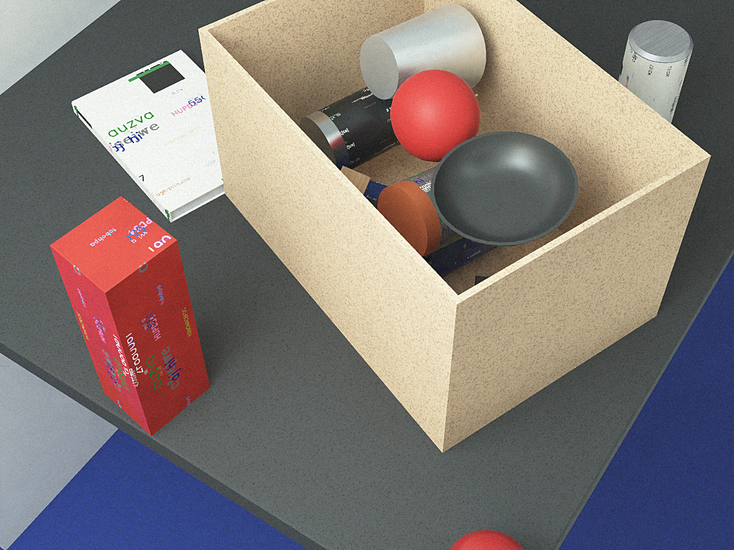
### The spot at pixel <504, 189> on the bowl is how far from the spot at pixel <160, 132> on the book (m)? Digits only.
0.436

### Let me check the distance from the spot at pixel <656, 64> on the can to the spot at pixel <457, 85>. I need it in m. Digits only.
0.27

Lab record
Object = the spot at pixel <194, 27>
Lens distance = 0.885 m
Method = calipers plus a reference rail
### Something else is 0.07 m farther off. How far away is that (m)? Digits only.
0.955

